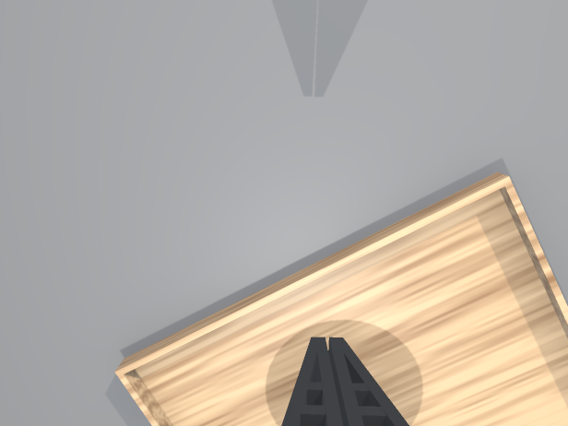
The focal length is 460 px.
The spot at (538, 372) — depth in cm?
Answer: 24.1 centimeters.
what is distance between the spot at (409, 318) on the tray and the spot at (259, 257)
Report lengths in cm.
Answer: 8.4 centimeters.
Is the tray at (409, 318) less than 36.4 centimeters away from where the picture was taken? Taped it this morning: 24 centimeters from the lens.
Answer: Yep.
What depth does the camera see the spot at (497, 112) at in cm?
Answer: 21.6 centimeters.
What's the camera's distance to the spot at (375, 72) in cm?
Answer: 21.5 centimeters.
